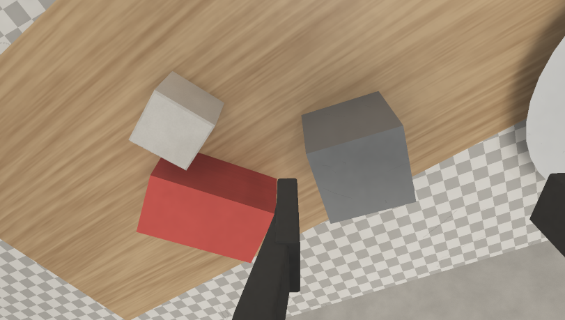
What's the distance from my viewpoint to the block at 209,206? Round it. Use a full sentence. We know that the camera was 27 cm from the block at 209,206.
The z-distance from the camera to the block at 209,206 is 27 cm.
